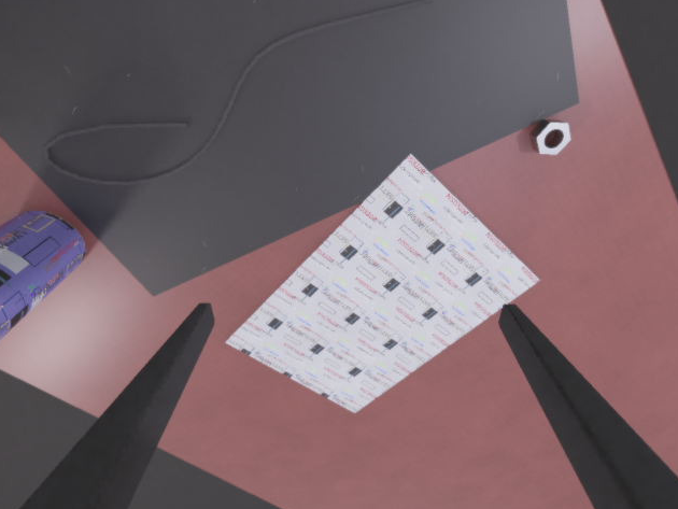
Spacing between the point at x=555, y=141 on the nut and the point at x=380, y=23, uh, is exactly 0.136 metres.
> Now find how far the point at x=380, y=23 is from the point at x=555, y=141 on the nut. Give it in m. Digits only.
0.136
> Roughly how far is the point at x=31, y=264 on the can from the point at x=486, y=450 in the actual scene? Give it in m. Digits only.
0.48
